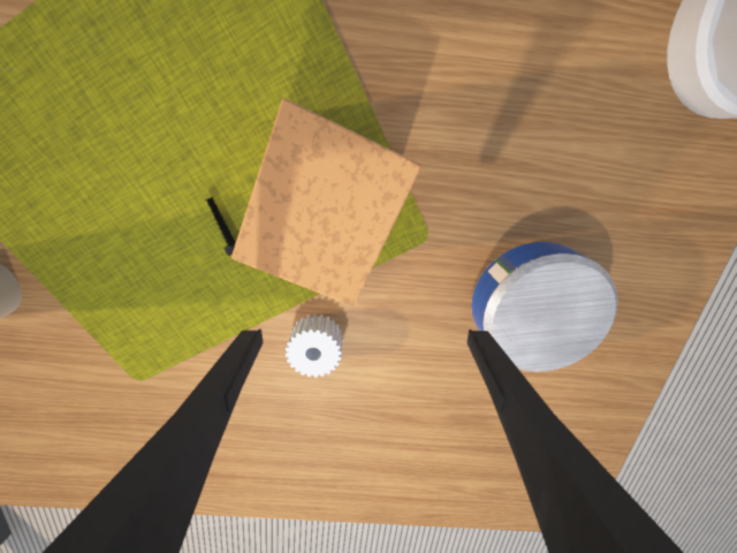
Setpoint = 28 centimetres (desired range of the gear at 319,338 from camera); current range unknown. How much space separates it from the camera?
23.3 centimetres
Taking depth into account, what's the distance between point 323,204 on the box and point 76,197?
18 centimetres
